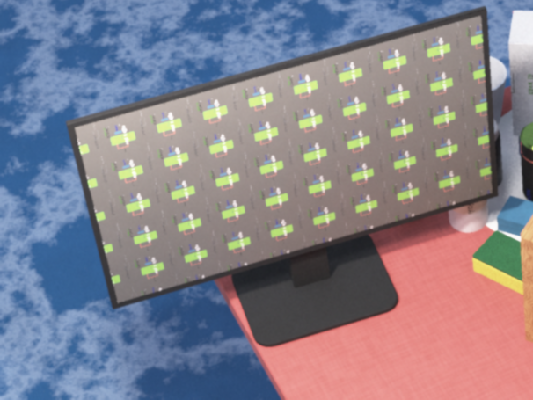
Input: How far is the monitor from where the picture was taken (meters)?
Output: 2.95 m
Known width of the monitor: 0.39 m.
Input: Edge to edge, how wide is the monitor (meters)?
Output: 0.39 m
